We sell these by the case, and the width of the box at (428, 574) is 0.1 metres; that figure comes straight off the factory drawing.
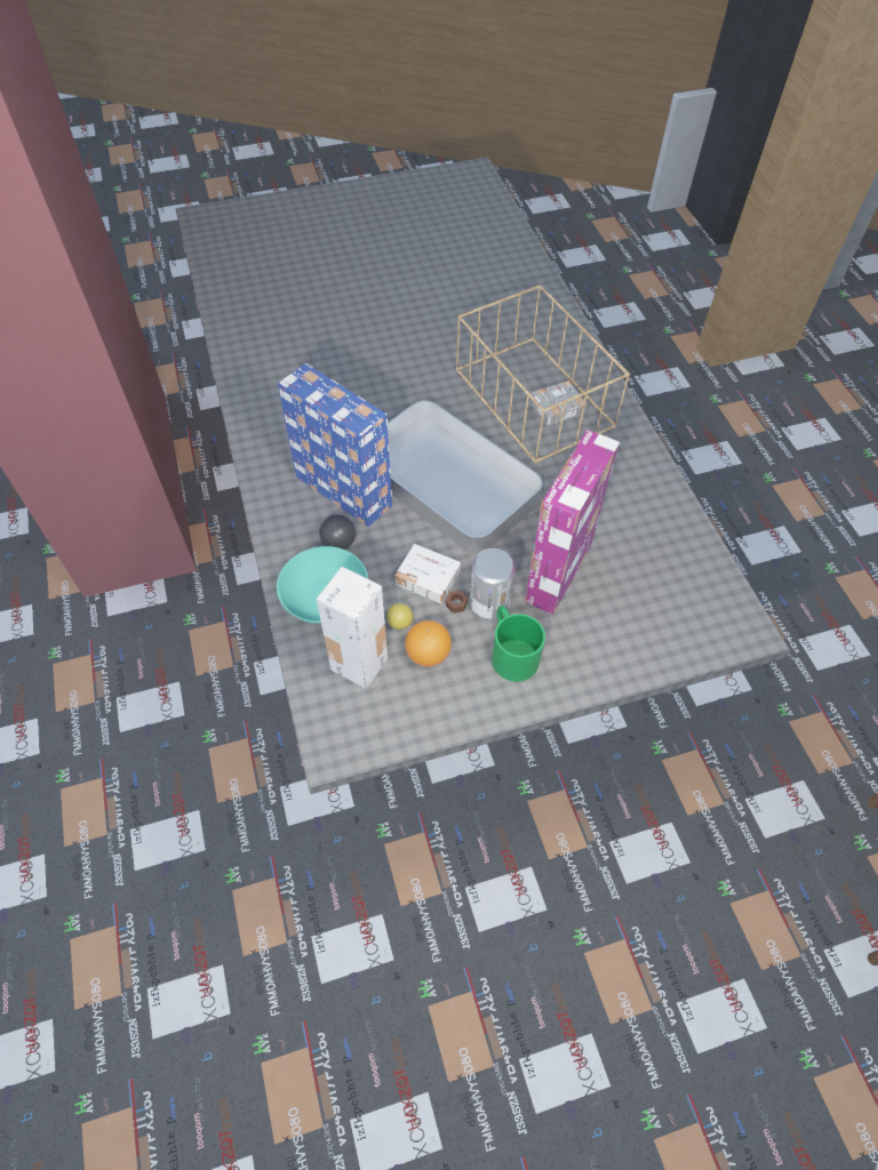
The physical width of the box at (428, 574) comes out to 0.1 metres.
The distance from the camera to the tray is 1.69 metres.
